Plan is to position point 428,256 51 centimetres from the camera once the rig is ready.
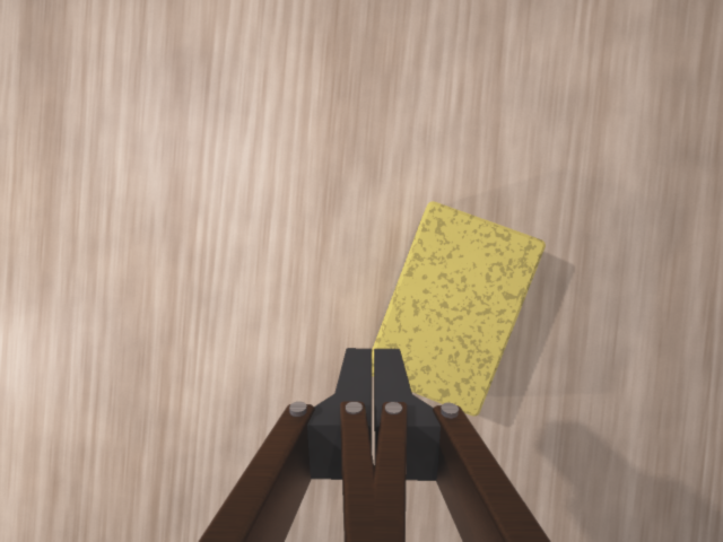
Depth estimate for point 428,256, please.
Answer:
23.9 centimetres
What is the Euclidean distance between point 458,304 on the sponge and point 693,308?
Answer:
15.3 centimetres
